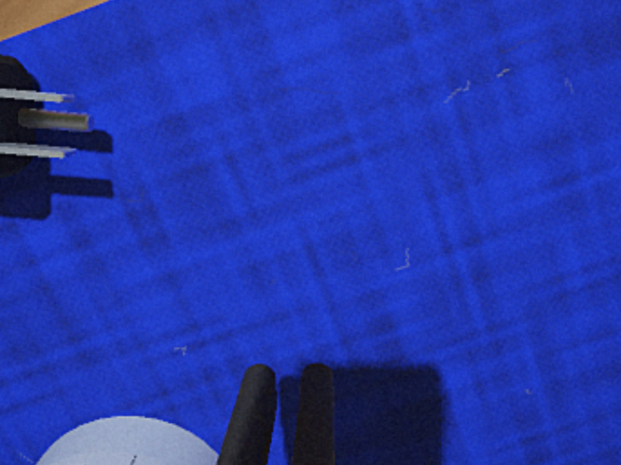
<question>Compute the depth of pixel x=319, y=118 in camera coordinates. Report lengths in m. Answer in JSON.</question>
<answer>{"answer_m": 0.128}</answer>
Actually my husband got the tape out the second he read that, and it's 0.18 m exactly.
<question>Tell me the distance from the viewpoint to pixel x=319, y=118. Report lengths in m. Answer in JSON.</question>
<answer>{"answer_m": 0.18}</answer>
